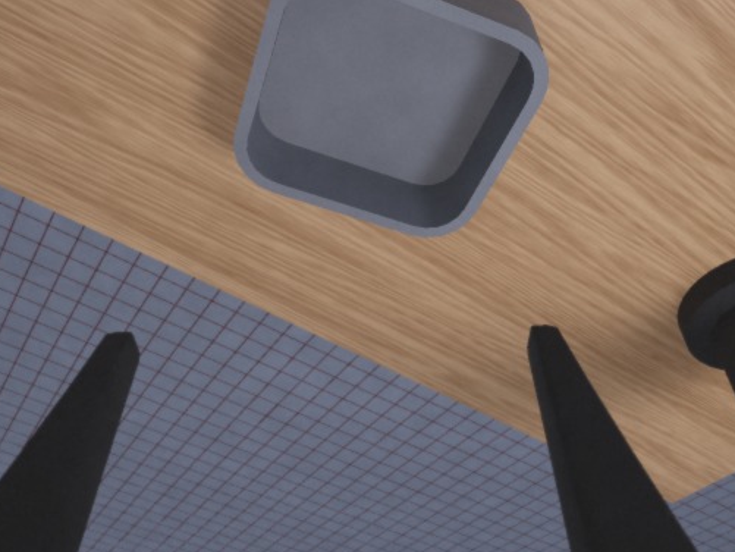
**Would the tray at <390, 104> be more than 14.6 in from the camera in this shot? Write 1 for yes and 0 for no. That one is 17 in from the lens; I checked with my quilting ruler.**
1

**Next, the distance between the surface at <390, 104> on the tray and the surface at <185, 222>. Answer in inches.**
7.1

